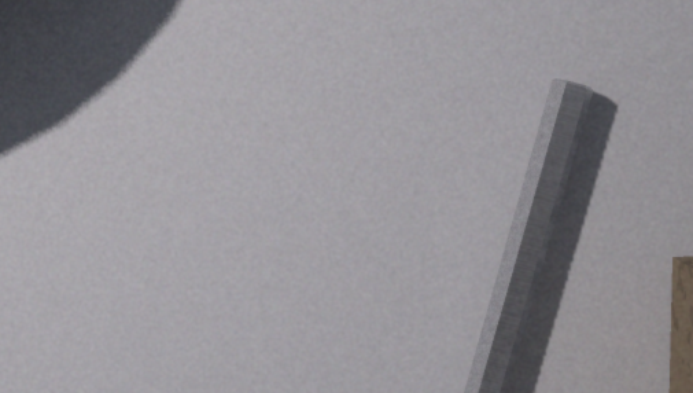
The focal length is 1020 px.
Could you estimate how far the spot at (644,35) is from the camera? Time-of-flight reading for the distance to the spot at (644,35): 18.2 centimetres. It's 18.2 centimetres away.
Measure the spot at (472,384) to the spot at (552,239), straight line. I get 3 centimetres.
